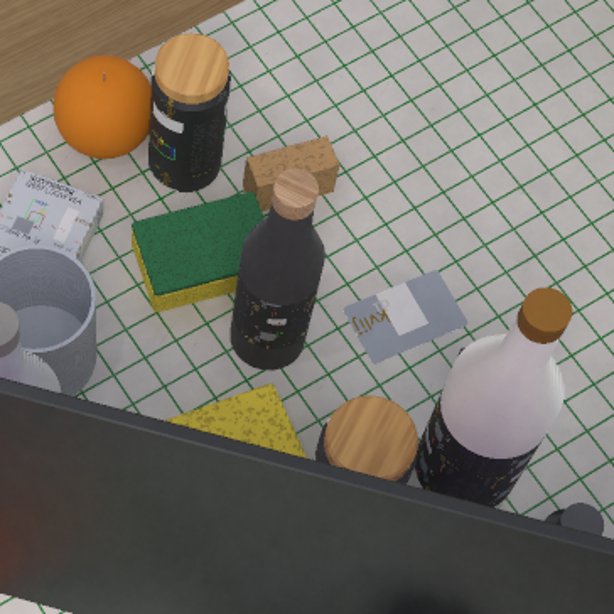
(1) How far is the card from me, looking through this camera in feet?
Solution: About 4.5 ft
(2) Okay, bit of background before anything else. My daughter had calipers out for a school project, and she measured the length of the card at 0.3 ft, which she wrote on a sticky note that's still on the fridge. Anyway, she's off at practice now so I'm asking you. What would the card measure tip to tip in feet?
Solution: 0.3 ft
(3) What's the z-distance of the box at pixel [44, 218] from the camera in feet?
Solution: About 4.9 ft
